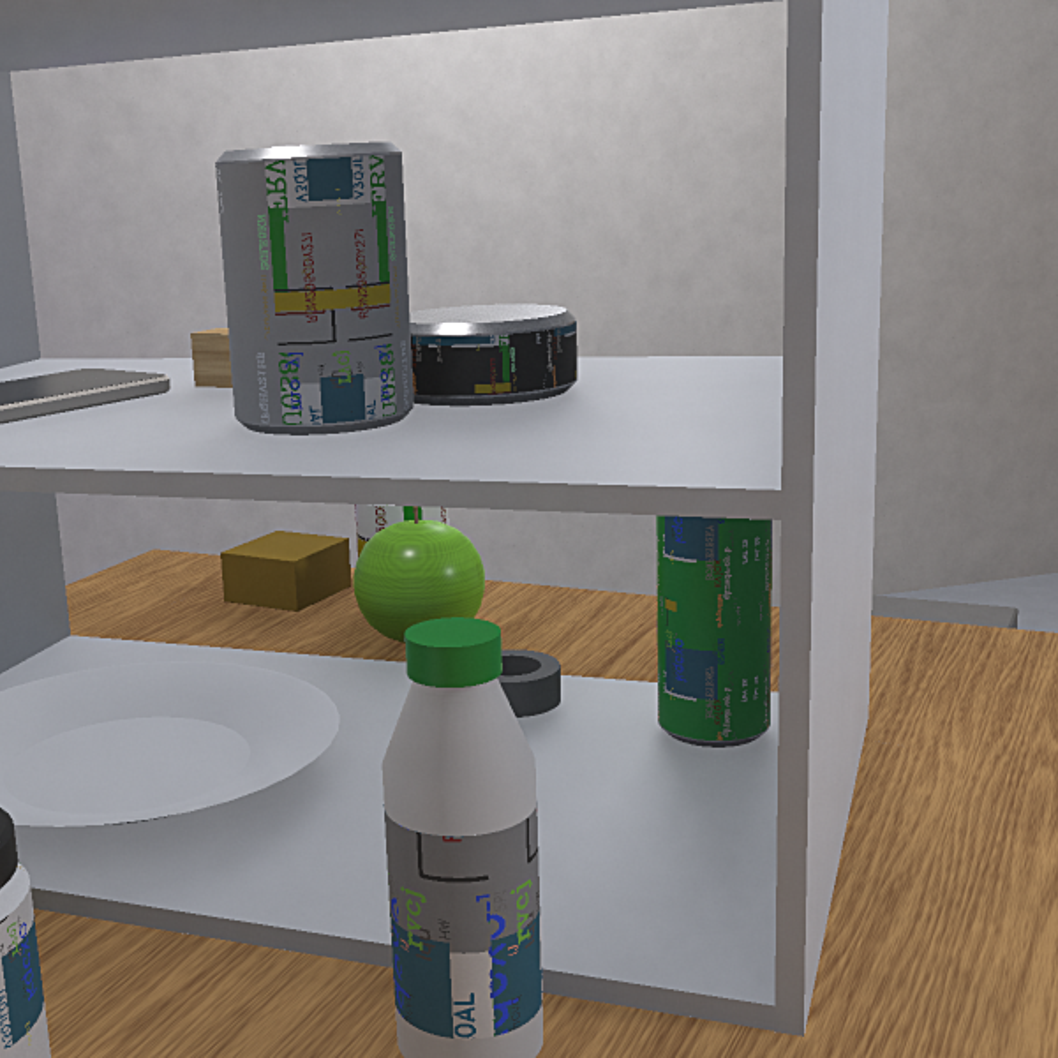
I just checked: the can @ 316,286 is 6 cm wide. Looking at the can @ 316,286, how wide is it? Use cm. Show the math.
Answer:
Physical size ≈ 6.0 cm (given)
So the width is 6.0 cm.
